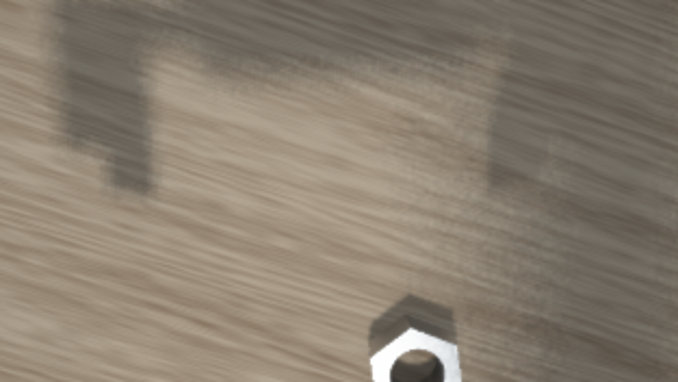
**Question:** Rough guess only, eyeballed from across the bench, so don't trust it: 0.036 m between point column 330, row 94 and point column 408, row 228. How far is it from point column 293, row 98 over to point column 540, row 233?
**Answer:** Around 0.086 m.

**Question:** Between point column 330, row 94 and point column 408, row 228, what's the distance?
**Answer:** Around 0.047 m.

